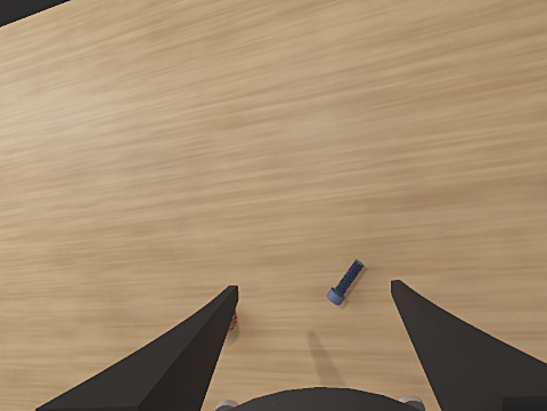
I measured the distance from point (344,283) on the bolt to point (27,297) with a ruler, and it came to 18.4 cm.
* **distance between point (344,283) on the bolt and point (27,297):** 18.4 cm
